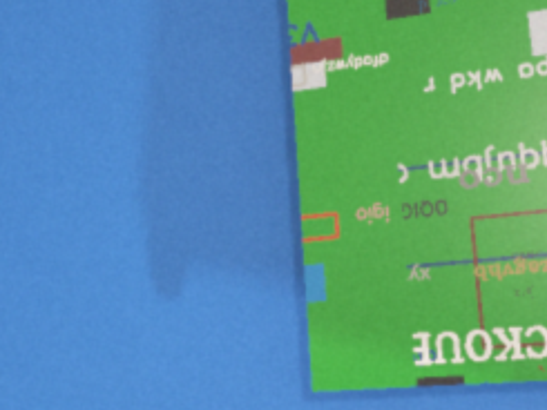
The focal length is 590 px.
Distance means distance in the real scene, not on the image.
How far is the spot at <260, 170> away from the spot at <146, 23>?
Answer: ~5.8 cm
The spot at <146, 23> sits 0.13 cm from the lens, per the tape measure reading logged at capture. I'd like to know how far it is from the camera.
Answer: It looks closer to 18.4 cm, so I'd double-check that 0.13 cm.
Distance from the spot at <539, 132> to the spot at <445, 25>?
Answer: ~3.6 cm
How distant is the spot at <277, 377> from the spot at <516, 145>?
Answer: ~8.3 cm
